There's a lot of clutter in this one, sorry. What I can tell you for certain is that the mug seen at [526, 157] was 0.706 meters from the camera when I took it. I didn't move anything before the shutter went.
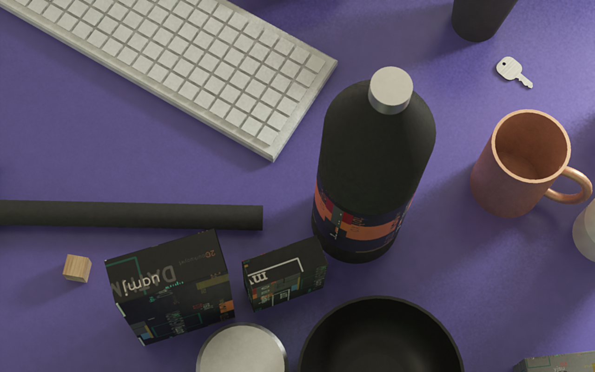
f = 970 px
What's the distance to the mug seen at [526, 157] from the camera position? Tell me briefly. From what you told me, 0.706 meters.
